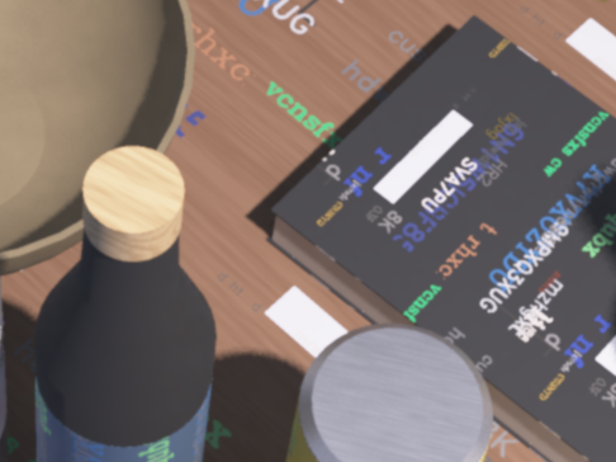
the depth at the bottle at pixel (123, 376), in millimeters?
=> Its depth is about 742 millimetres.
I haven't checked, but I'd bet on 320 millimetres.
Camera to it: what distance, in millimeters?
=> The depth is 742 millimetres.
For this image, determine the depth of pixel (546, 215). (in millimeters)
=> The camera is 941 millimetres from pixel (546, 215).
